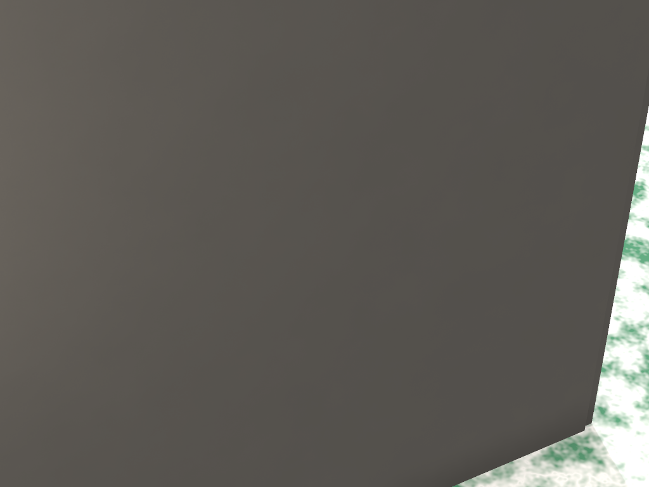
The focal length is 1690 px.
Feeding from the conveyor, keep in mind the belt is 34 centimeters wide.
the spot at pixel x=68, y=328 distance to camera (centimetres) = 88
